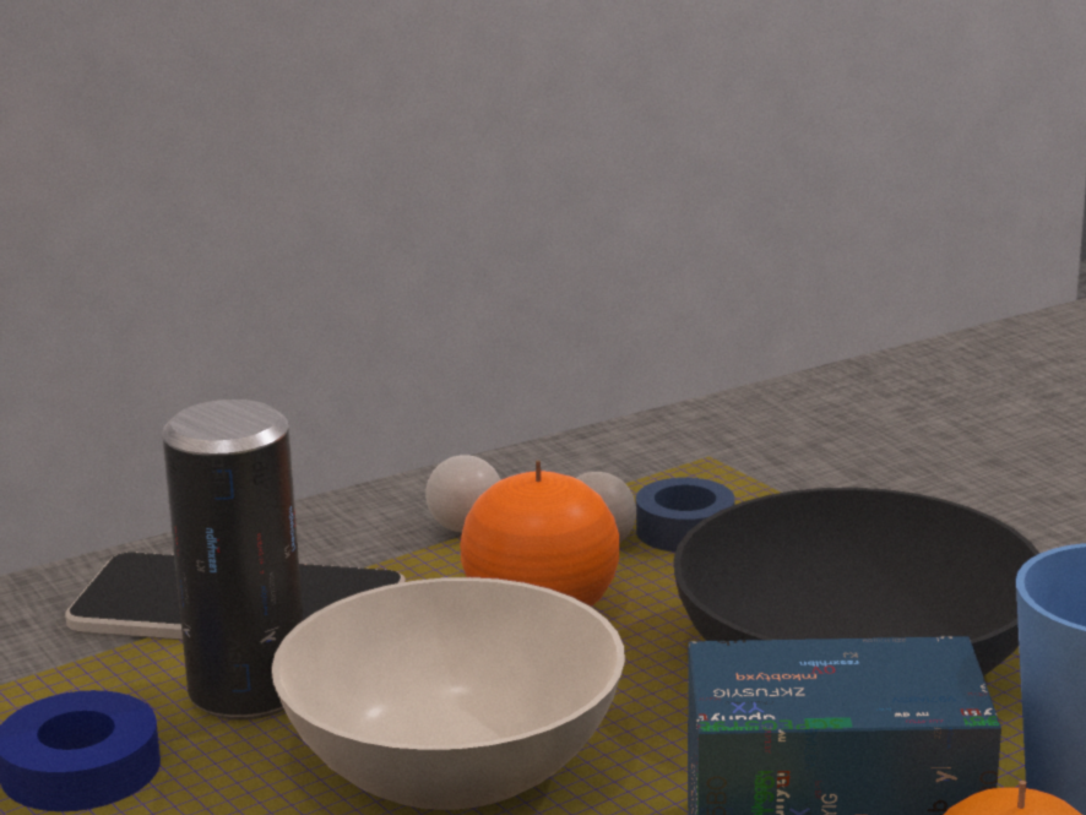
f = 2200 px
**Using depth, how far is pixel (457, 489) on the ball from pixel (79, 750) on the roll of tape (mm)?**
271 millimetres.

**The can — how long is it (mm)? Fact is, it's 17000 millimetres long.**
About 140 millimetres, going by the photo. Is 17000 millimetres a typo?

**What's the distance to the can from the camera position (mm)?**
927 millimetres.

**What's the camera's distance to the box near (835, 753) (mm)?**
812 millimetres.

